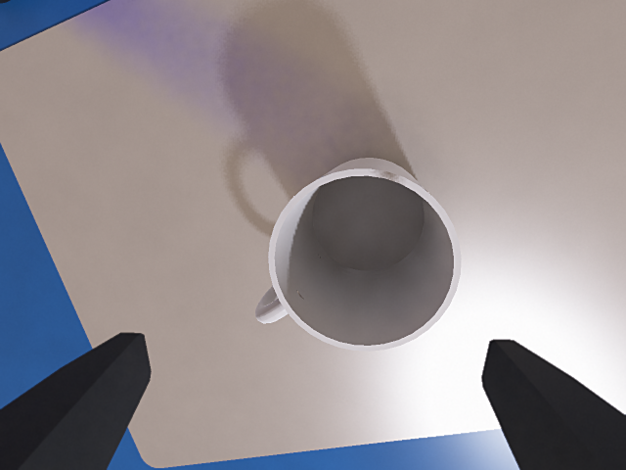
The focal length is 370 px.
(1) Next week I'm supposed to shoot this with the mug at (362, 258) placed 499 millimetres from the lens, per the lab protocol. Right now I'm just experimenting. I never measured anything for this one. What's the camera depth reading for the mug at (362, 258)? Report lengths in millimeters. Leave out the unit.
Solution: 276
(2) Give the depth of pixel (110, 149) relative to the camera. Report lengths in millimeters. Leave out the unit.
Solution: 292
